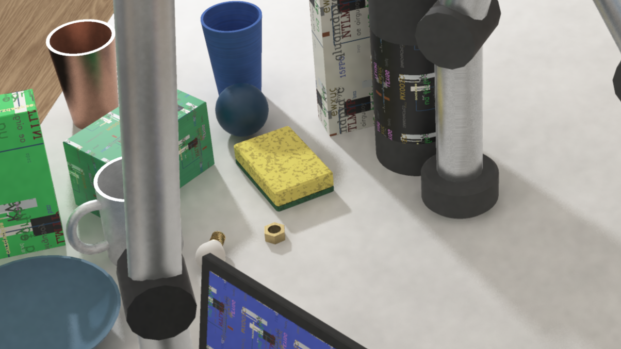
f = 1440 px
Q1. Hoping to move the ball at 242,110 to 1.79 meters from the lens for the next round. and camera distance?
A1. 1.5 meters

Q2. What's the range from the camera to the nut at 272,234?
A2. 1.38 meters

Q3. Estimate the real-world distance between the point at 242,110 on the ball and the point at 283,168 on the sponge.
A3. 0.09 meters

